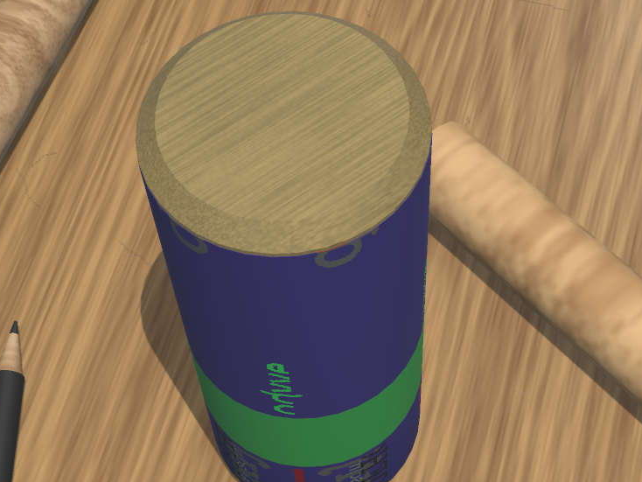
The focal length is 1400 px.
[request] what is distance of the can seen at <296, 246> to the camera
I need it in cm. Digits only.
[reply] 23.6
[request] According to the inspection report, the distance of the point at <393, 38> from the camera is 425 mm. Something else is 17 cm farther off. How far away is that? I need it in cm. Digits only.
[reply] 59.5
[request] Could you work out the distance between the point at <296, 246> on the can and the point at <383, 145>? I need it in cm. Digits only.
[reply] 2.4
